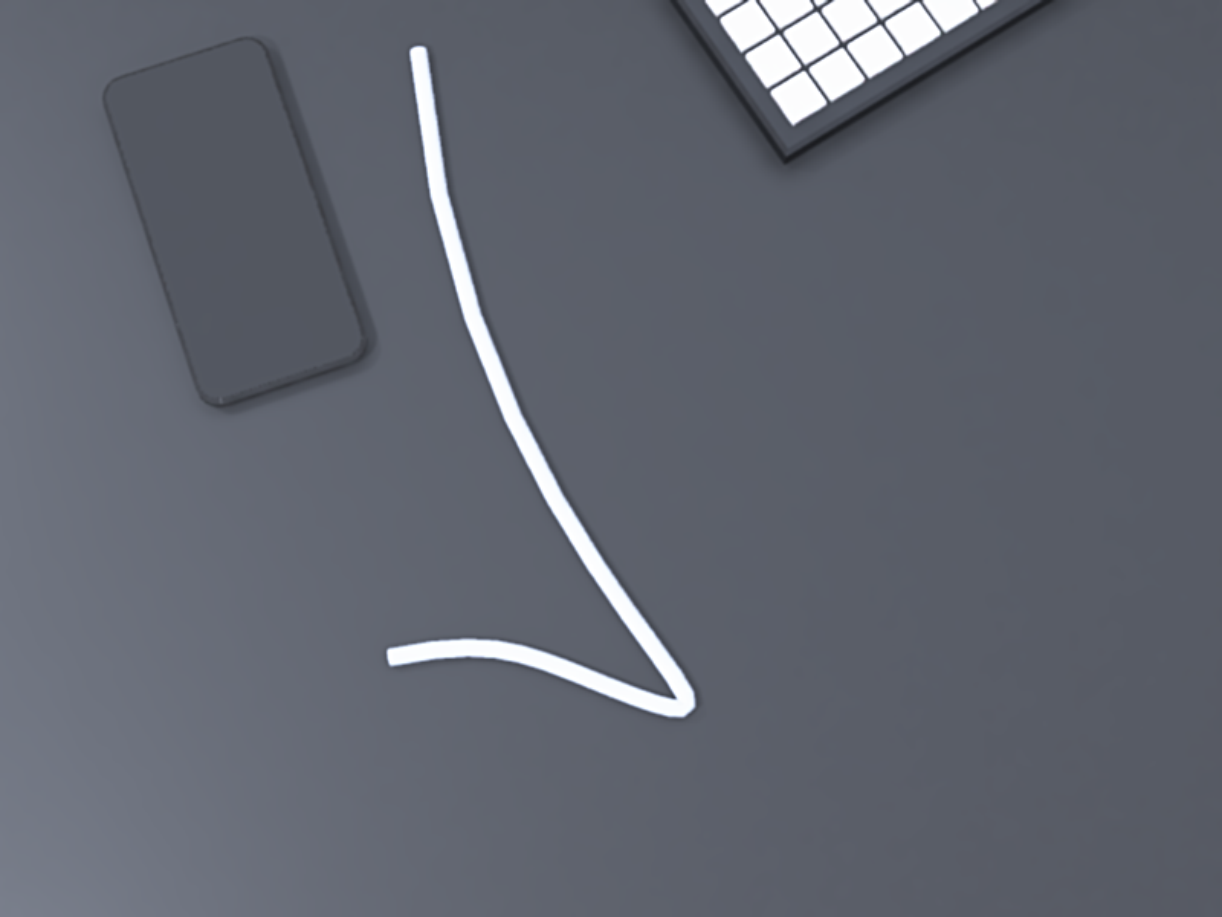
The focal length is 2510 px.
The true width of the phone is 7.1 cm.
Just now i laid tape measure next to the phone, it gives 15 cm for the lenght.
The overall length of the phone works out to 15 cm.
